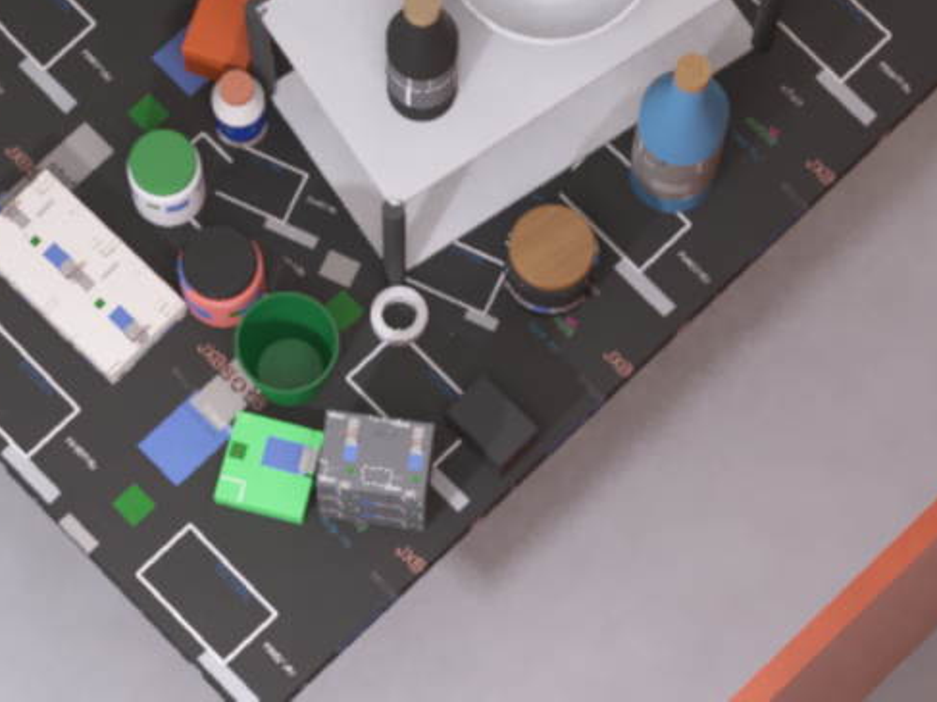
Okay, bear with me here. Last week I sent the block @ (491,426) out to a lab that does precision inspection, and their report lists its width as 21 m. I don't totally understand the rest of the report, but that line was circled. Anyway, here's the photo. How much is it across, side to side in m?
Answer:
21 m can't be right. It looks like about 0.08 m.
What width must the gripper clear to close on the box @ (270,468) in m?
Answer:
Something like 0.08 m.
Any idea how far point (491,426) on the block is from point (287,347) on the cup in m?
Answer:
About 0.2 m.
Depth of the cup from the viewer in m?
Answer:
3.68 m.
